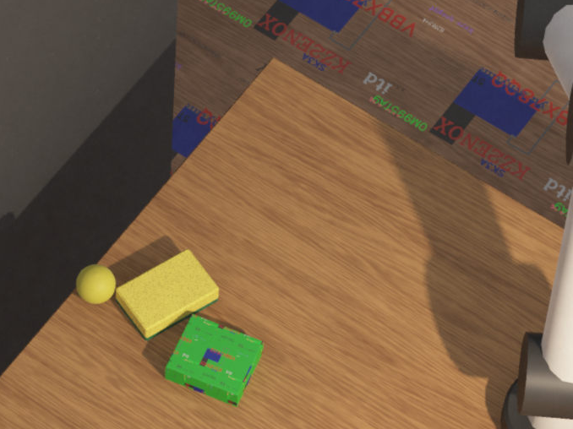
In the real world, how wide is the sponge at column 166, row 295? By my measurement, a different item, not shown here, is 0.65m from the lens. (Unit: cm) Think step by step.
Distance ≈ 302.3 cm
Edges: (152, 268), (182, 320)
Size in the image = sqrt((182 - 152)^2 + (320 - 268)^2) = 60 px
Focal length ≈ 2790 px
Actual size = distance * size in the image / focal length = 302.3 * 60 / 2790 = 6.5 cm
